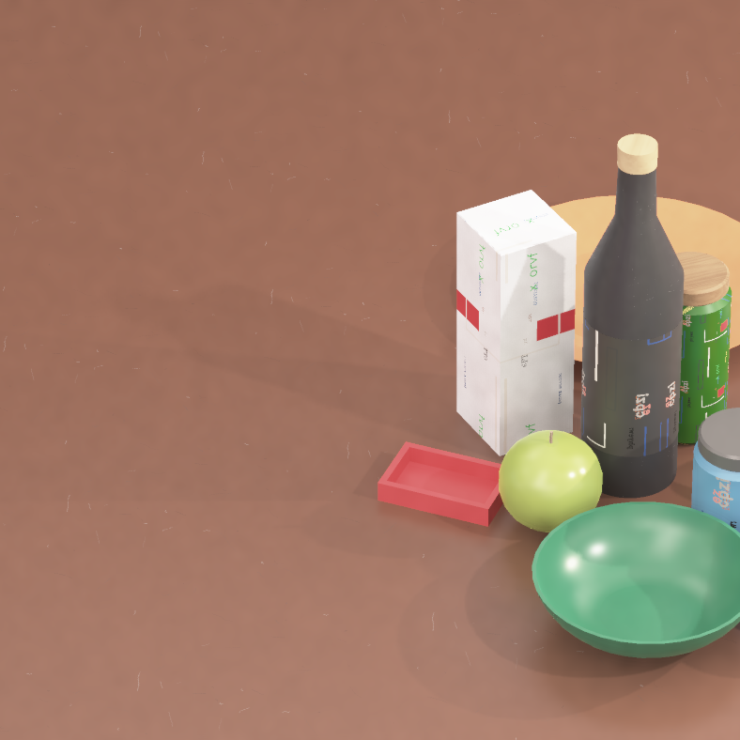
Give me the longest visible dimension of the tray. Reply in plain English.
0.1 m or so.
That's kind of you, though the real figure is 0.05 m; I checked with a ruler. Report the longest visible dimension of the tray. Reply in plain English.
0.05 m.
